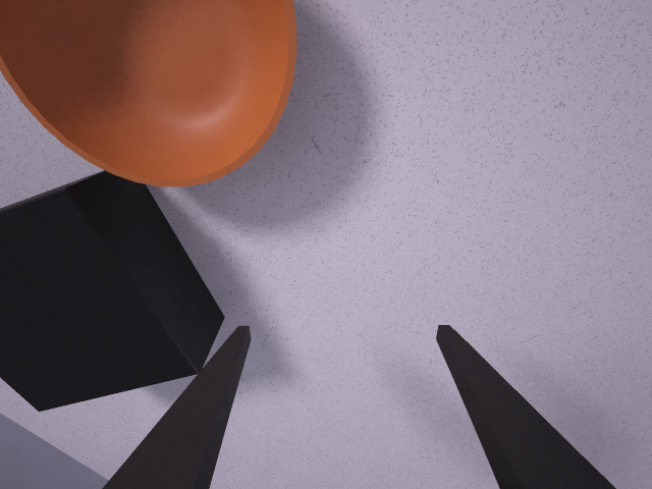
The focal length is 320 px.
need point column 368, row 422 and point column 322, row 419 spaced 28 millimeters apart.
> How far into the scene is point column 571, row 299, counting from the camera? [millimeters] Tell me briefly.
Depth: 201 millimeters.
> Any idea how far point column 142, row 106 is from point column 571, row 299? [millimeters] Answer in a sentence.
It comes to 262 millimeters.
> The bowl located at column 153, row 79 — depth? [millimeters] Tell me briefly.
Approximately 144 millimeters.
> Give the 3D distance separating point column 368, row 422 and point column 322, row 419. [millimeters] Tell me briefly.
Approximately 37 millimeters.
